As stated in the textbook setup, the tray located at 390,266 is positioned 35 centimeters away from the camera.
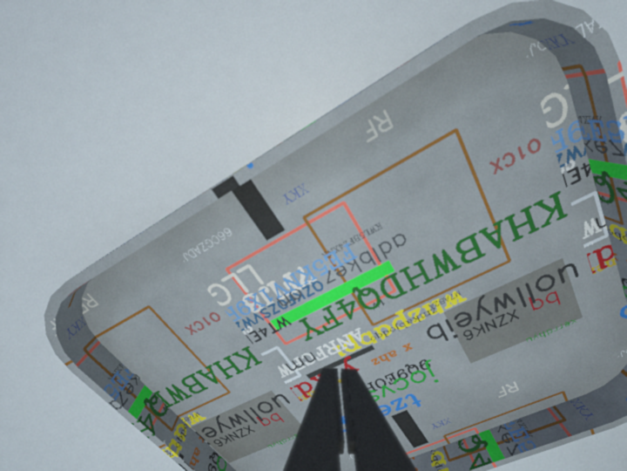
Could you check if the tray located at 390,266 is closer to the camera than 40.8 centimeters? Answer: Yes.
